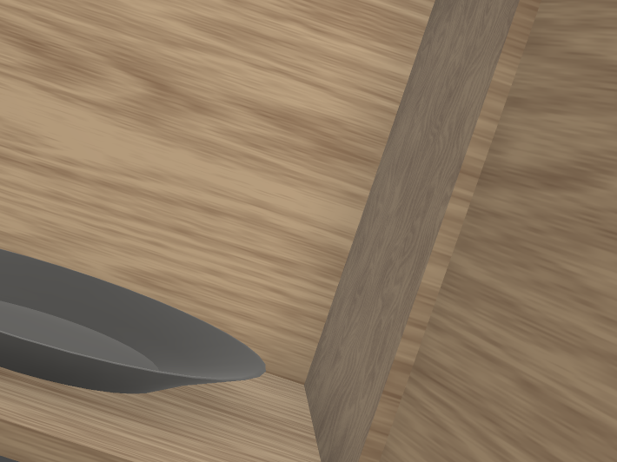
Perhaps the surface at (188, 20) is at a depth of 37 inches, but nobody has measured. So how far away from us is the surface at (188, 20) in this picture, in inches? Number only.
26.8

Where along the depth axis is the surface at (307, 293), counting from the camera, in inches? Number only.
27.4

